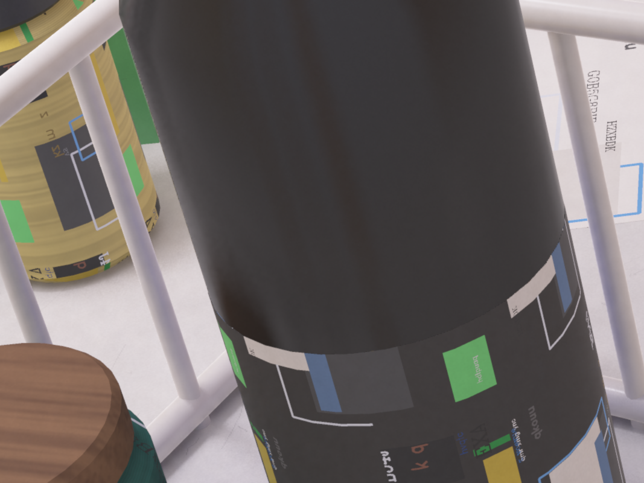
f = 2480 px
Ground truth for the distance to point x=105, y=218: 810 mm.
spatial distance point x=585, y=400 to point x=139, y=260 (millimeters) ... 199
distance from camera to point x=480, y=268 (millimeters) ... 502
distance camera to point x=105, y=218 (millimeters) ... 810
